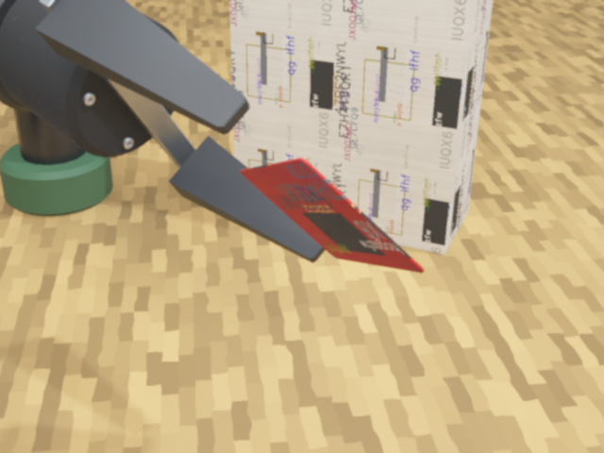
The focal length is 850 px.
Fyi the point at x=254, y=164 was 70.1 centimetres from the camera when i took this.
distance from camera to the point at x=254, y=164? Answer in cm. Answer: 70.1 centimetres
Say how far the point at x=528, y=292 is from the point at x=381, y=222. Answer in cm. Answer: about 12.6 centimetres
